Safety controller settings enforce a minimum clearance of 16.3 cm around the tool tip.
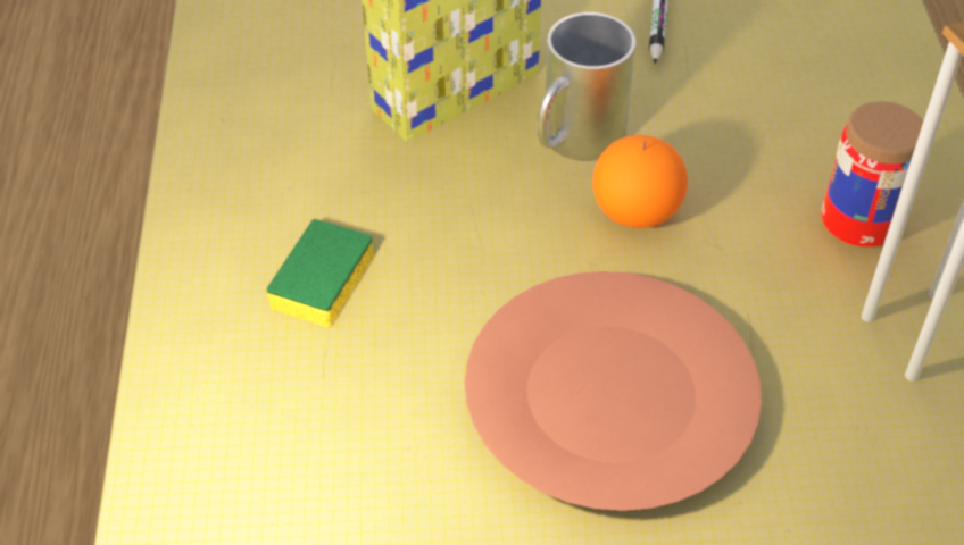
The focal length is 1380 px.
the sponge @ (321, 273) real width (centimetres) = 6.3
